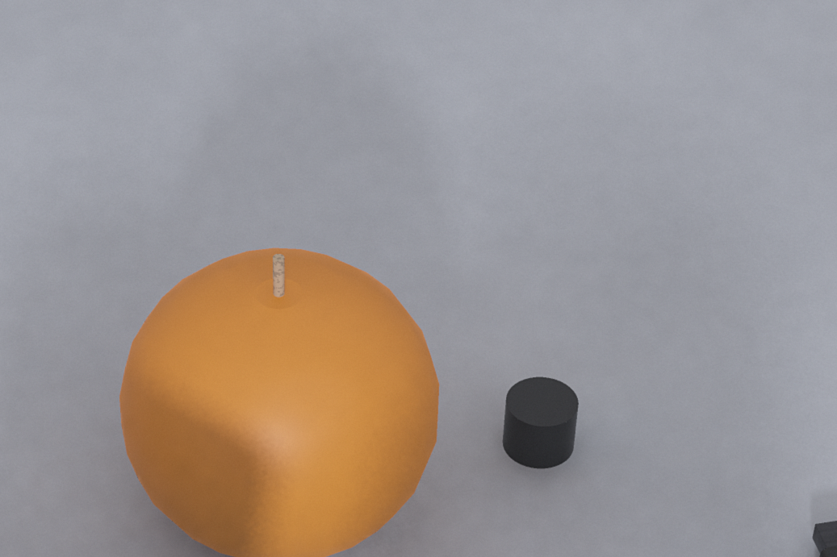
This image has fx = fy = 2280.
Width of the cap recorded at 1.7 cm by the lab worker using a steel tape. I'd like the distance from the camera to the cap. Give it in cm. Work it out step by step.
Actual size ~ 1.7 cm, as given
Edges: (505, 419), (575, 425)
Size in pixels = sqrt((575 - 505)**2 + (425 - 419)**2) = 70 px
Depth = focal length * actual size / size in pixels = 2280 * 1.7 / 70 = 55.4 cm
